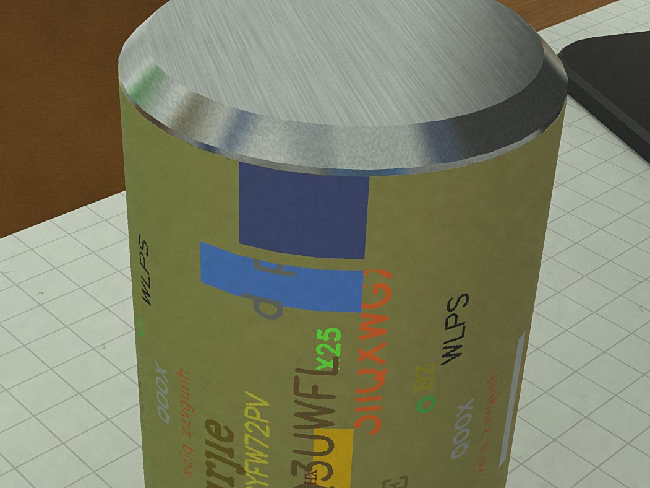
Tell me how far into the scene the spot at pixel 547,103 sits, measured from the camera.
0.164 m.
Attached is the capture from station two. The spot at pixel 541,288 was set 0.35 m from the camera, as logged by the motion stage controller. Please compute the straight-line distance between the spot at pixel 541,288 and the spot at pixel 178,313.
0.191 m.
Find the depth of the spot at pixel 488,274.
0.173 m.
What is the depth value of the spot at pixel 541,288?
0.35 m.
